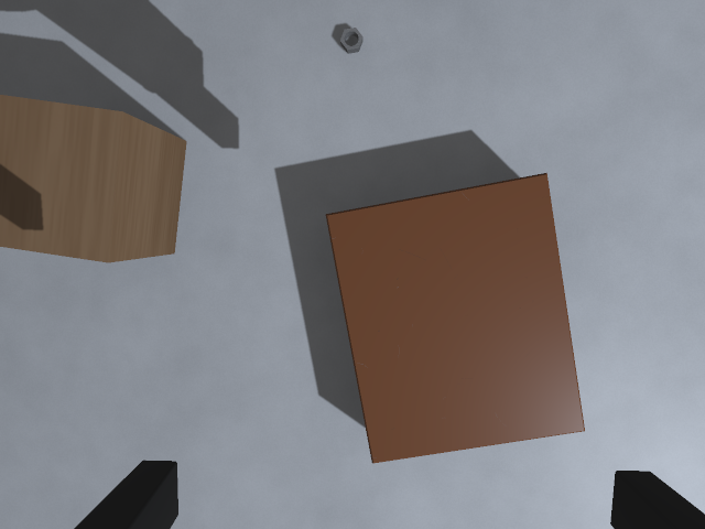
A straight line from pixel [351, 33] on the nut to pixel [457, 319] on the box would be 14.5cm long.
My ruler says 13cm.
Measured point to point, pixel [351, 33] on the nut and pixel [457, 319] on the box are 13cm apart.
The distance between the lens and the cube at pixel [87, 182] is 15.2cm.
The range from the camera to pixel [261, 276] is 20.5cm.
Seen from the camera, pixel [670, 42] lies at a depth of 18.8cm.
